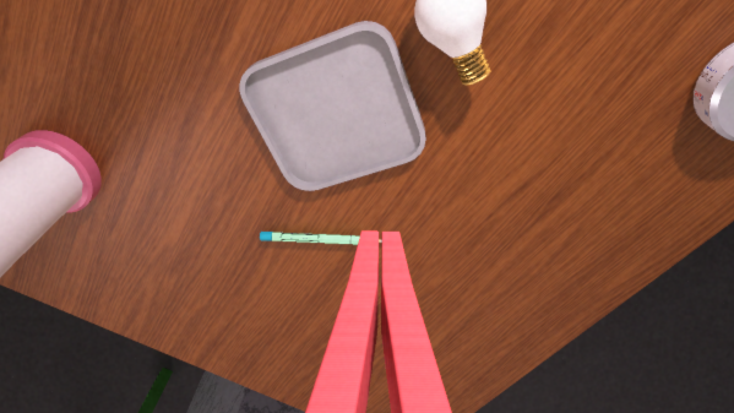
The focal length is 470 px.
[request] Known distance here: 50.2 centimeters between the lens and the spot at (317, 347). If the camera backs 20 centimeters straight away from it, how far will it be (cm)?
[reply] 70.2 centimeters
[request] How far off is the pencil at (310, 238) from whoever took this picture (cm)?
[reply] About 41.2 centimeters
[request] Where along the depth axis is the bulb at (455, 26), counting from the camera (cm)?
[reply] About 27.3 centimeters
